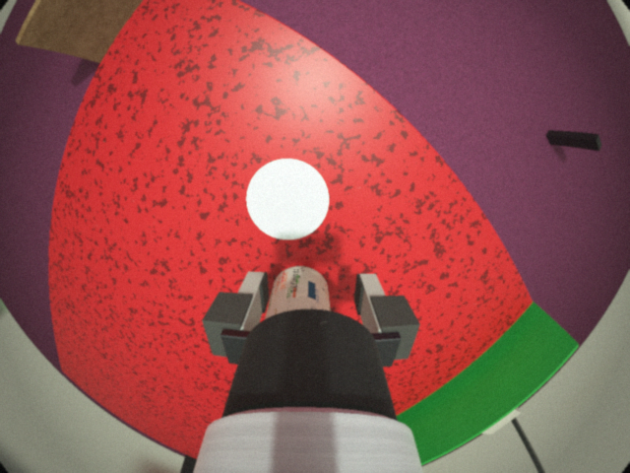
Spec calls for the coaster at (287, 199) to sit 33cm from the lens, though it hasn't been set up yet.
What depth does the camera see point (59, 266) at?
28cm from the camera.
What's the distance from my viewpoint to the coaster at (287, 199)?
Maybe 24.8cm.
